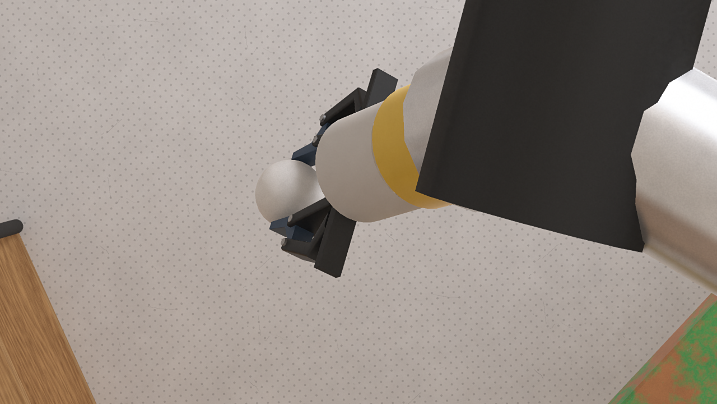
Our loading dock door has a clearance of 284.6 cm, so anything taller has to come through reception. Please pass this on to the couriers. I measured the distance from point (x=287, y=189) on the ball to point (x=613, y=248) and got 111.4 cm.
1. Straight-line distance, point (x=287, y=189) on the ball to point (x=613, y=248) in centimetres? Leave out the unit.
111.4
